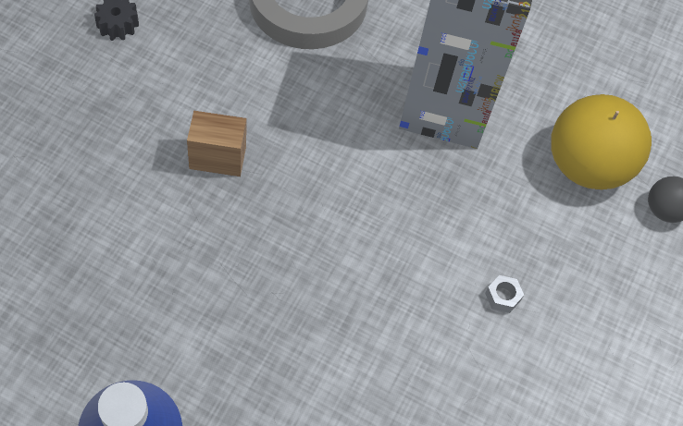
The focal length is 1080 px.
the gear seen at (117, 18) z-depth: 995 mm
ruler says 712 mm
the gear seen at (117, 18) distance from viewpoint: 712 mm
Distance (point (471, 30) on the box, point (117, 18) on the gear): 249 mm
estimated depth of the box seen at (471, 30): 602 mm
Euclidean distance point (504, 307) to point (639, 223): 109 mm
